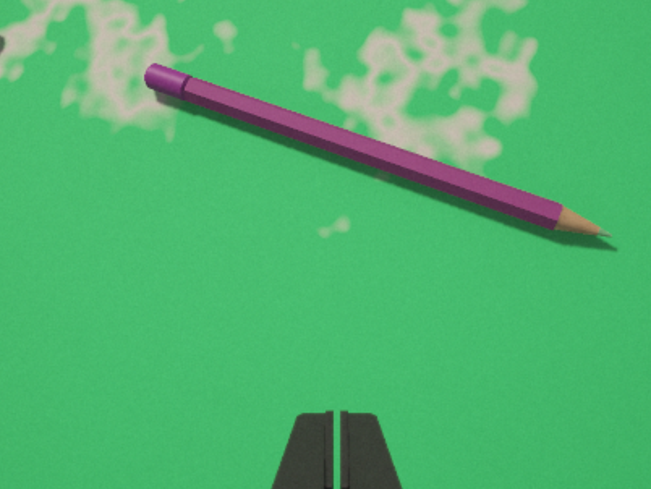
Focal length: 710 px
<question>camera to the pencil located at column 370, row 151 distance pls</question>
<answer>Approximately 18 cm</answer>
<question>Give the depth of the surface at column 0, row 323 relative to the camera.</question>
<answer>Approximately 19.1 cm</answer>
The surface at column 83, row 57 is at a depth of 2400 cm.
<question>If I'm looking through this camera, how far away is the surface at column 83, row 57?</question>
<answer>It looks closer to 20.5 cm, so I'd double-check that 2400 cm.</answer>
